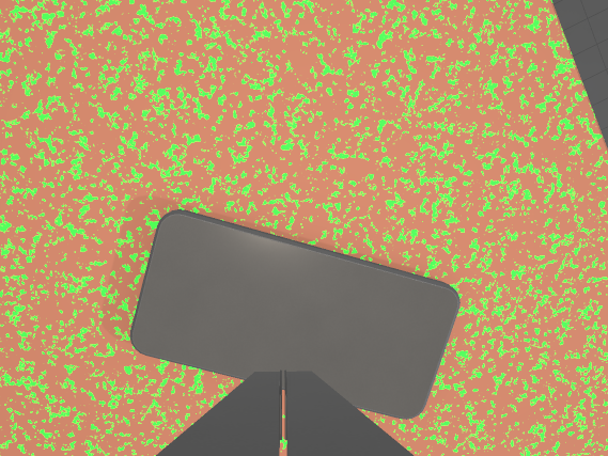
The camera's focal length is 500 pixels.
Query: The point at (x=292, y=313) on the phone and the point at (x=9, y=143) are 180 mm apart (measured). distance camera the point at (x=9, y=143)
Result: around 268 mm
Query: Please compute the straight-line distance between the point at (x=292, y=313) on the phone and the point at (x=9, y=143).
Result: 180 mm
